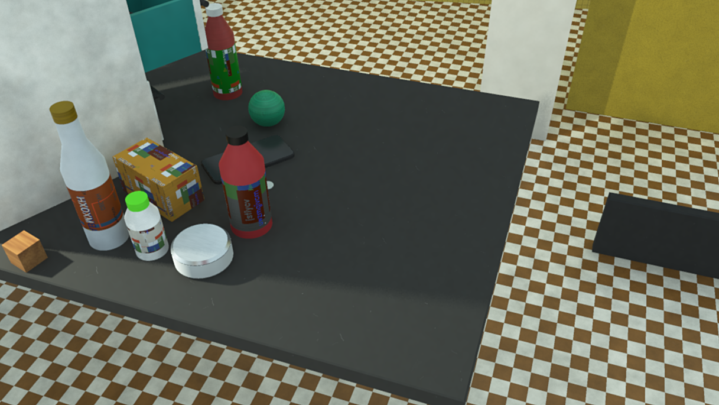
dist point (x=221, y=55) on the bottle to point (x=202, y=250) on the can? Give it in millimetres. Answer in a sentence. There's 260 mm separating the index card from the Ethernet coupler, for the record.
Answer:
They're about 462 mm apart.
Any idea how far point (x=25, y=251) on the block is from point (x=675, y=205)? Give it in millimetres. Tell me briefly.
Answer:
Looks like 1652 mm.
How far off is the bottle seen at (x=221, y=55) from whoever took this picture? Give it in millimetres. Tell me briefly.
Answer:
1213 mm or so.
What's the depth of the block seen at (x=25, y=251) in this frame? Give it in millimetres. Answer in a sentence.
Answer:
The block seen at (x=25, y=251) sits about 911 mm away.
